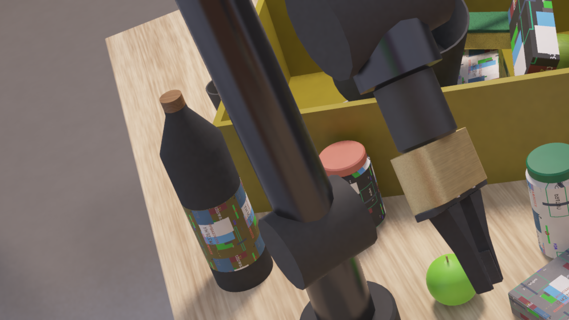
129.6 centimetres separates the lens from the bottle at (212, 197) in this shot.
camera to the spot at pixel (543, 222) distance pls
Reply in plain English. The spot at pixel (543, 222) has a depth from the camera of 122.9 centimetres.
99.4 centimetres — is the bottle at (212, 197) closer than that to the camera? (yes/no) no
